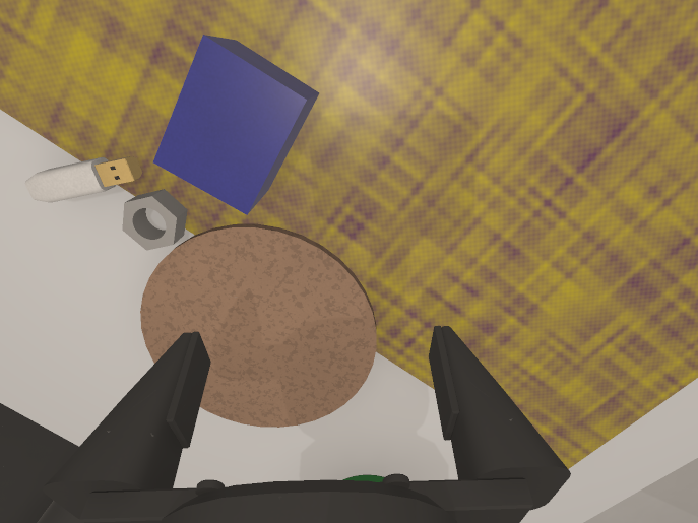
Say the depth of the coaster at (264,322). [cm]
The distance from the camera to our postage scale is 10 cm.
18.3

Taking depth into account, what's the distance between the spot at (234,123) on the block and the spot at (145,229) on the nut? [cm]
6.8

